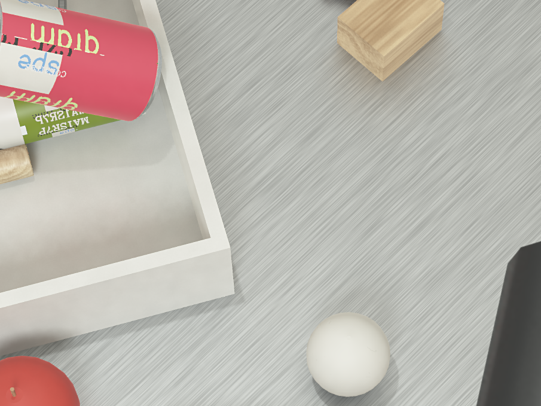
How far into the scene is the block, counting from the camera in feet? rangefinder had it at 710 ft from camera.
About 4.5 ft, going by the photo. Is 710 ft a typo?
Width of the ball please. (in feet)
0.2 ft
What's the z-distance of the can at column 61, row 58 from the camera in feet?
4.1 ft
